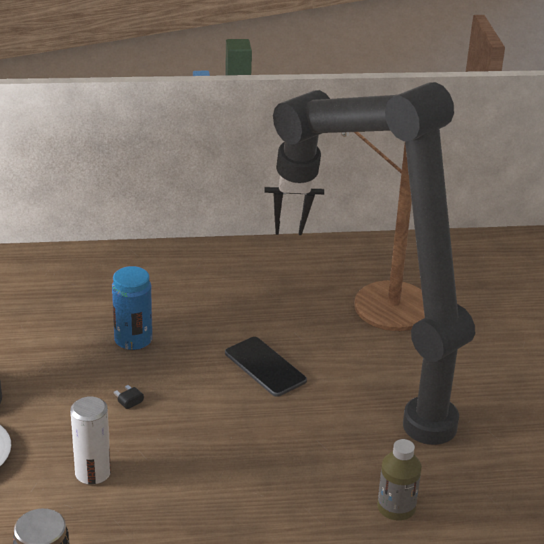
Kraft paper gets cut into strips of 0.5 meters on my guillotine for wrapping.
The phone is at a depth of 2.09 meters.
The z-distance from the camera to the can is 1.8 meters.
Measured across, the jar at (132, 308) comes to 0.06 meters.
